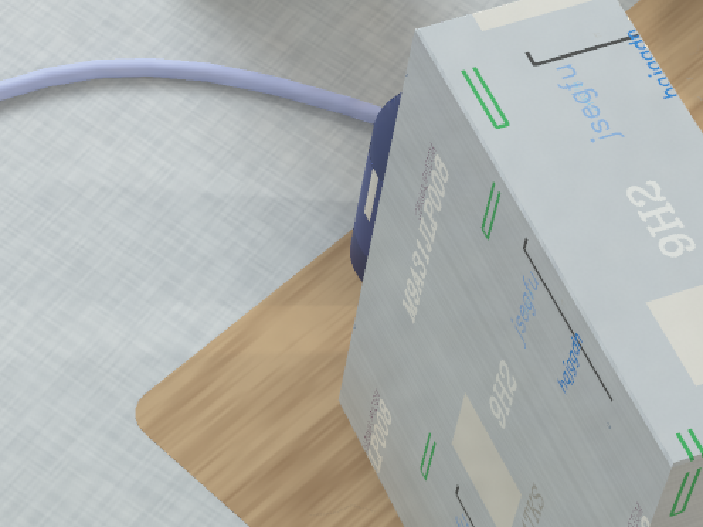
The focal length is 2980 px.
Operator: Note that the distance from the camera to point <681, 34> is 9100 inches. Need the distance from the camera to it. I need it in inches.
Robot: I think there's been a mix-up: it looks like 45.3 inches, not 9100 inches.
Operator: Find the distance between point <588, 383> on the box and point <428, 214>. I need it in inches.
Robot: 3.9 inches.
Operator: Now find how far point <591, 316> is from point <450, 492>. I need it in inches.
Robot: 6 inches.
